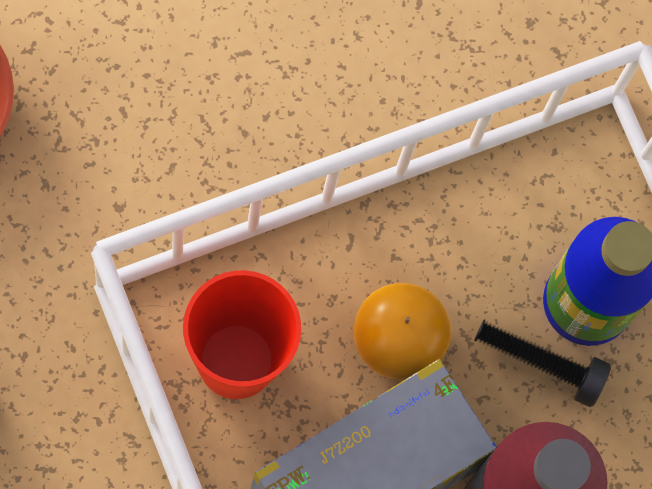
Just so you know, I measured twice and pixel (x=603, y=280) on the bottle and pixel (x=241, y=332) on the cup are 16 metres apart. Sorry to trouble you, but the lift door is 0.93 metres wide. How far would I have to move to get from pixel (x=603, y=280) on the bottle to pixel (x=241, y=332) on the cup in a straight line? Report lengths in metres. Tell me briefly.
It looks closer to 0.24 metres, so I'd double-check that 16 metres.
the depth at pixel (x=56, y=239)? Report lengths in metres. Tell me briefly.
About 1.62 metres from the camera.
